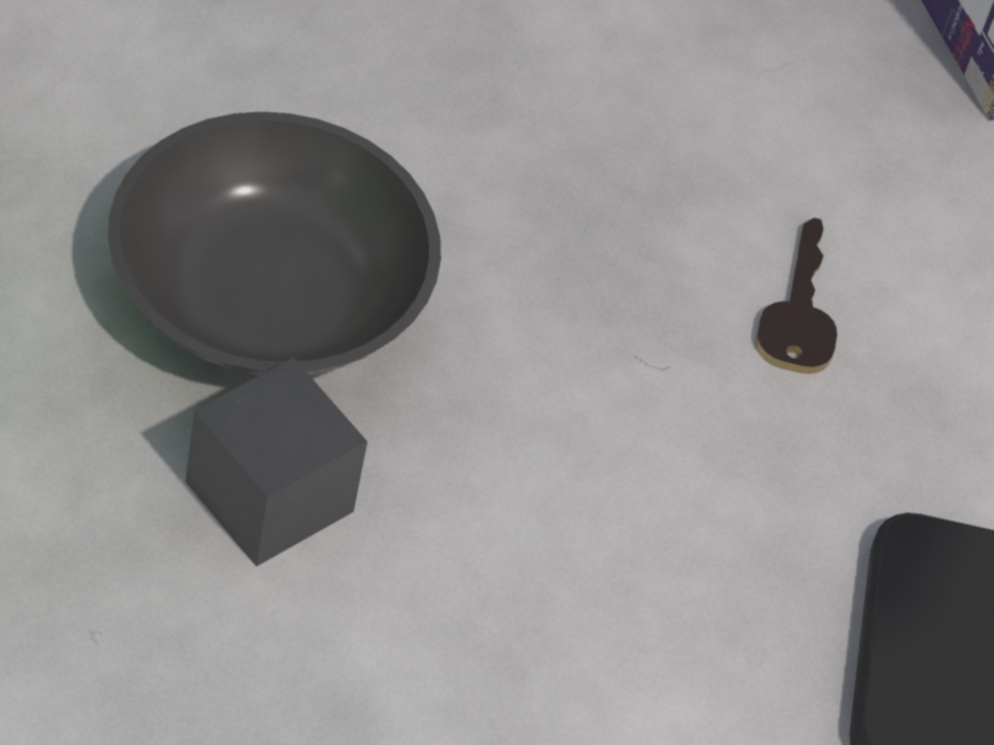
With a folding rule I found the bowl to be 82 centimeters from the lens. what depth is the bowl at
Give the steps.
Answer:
Depth ≈ 82.0 cm (as stated)
So the depth is 82.0 cm.
